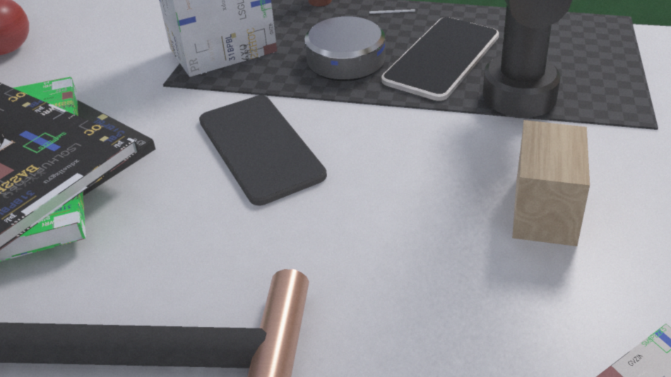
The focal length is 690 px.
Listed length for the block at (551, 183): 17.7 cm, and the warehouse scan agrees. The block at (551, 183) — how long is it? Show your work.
Actual span ≈ 17.7 cm (from the question)
So the length is 17.7 cm.
